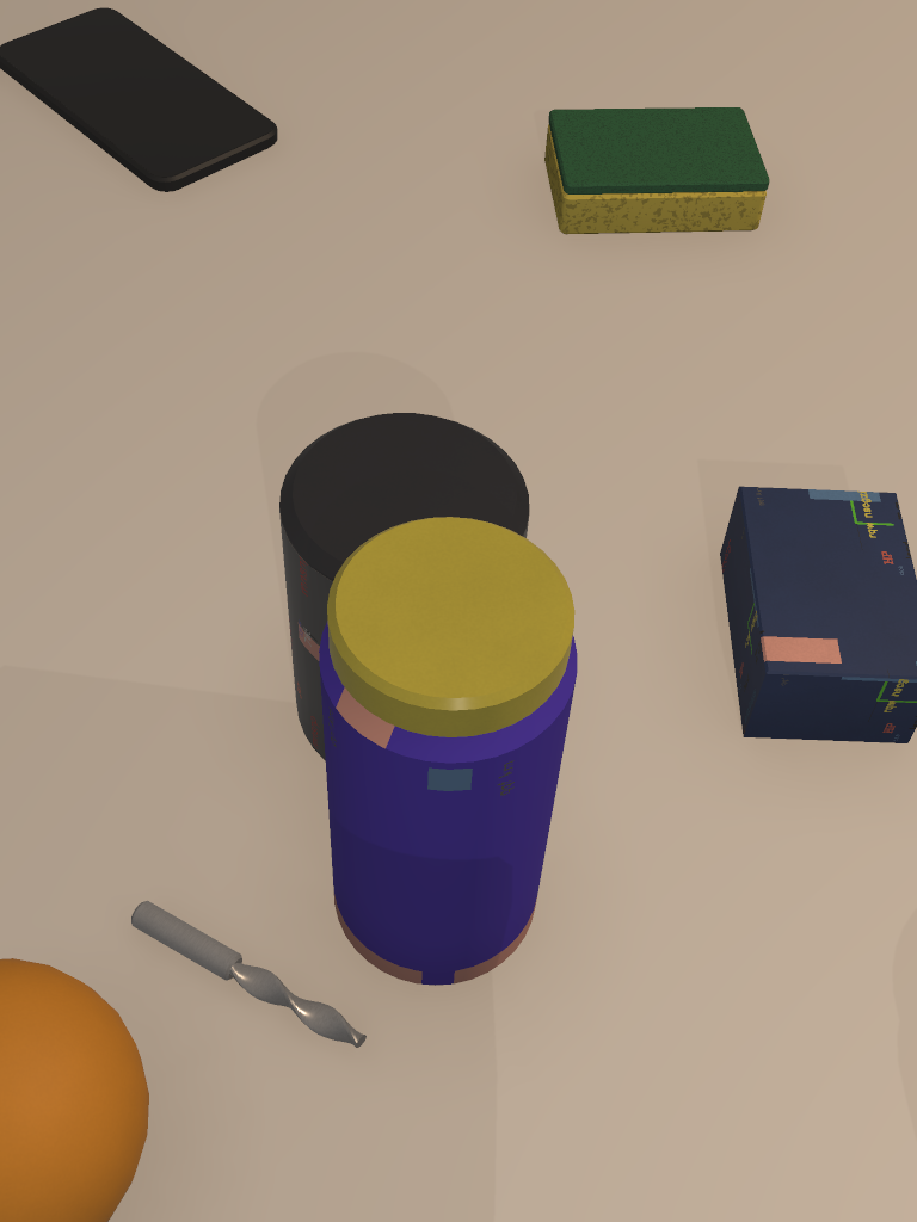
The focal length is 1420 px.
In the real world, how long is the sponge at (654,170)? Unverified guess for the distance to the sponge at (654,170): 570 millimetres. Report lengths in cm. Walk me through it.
Depth ≈ 67.5 cm
Edge pixels: (547, 171), (764, 169)
Apparent span = sqrt((764 - 547)^2 + (171 - 169)^2) = 217 px
Physical span = depth * apparent span / focal length = 67.5 * 217 / 1420 = 10.3 cm
